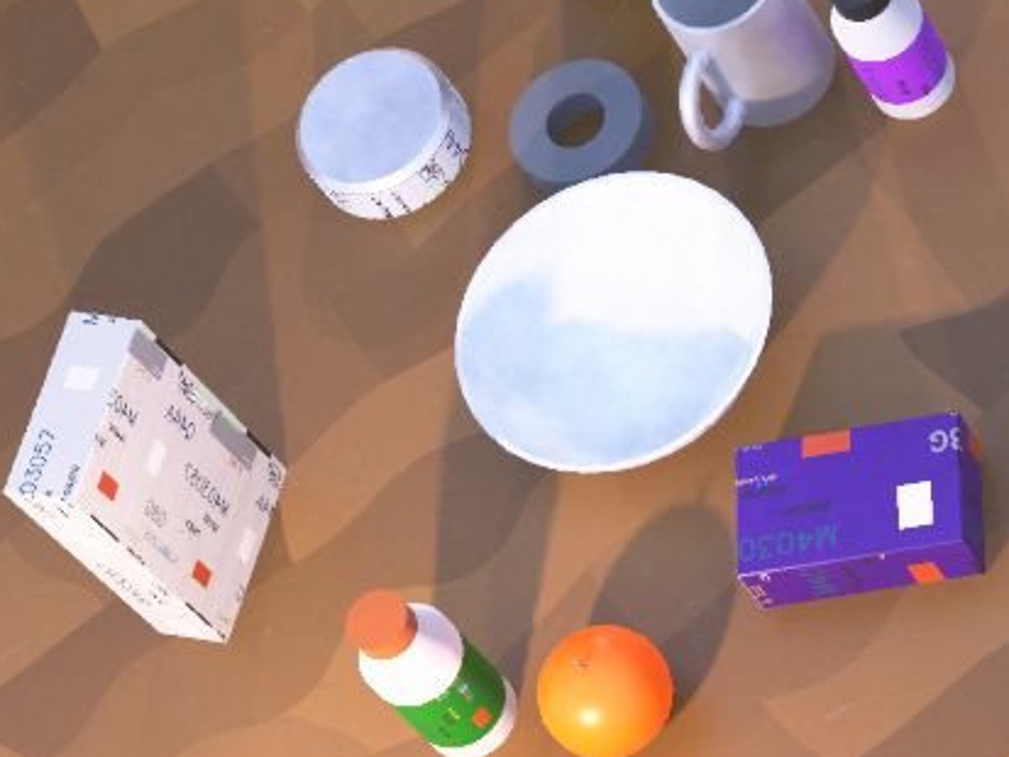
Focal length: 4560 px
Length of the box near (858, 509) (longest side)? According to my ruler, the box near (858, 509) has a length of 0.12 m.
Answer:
0.12 m
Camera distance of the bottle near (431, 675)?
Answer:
around 2.15 m
